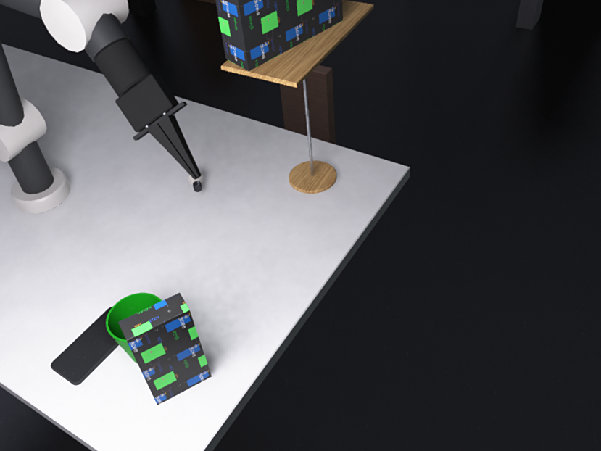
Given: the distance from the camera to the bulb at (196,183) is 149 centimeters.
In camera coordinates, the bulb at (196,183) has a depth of 149 centimeters.
